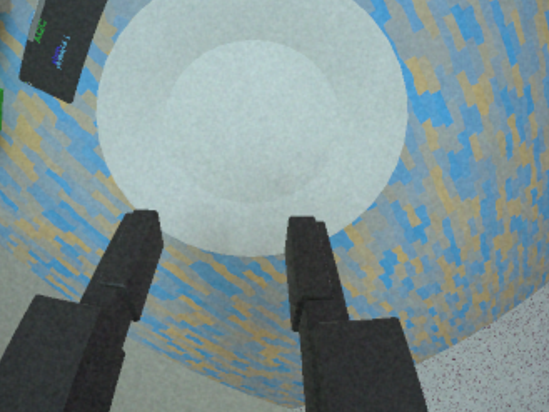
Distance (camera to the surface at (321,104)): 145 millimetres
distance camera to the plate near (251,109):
144 millimetres
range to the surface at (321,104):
145 millimetres
